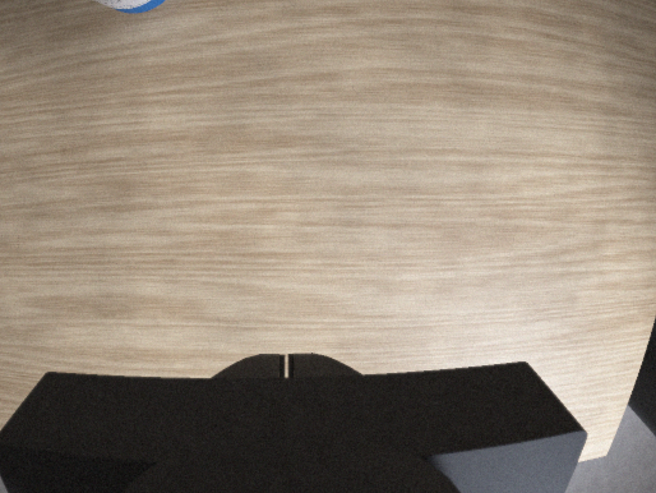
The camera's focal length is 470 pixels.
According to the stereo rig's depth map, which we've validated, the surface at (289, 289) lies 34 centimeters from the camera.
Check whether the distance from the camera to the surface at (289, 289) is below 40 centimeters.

Yes.

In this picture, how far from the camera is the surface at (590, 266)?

The camera is 35 centimeters from the surface at (590, 266).

